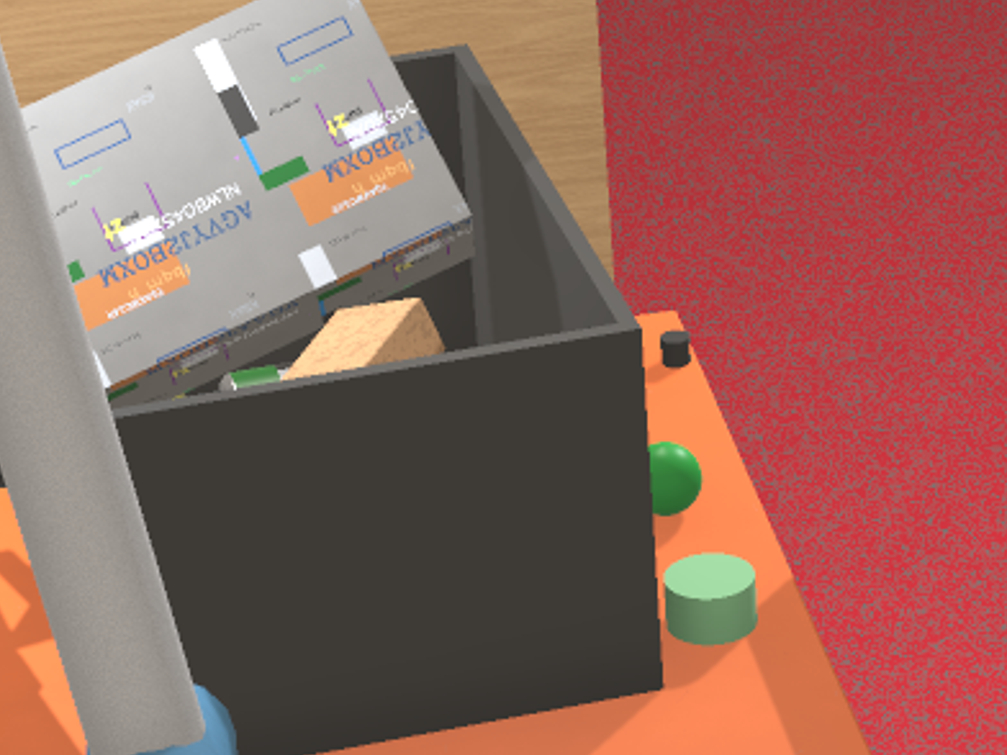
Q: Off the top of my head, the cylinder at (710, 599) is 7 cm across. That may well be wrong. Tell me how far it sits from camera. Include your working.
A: Real size ≈ 4.8 cm
Endpoints: (667, 601), (754, 595)
Size in the image = √((754 - 667)² + (601 - 595)²) = 87 px
Focal length ≈ 4800 px
Depth = focal length × real size / size in the image = 4800 × 4.8 / 87 = 264.8 cm
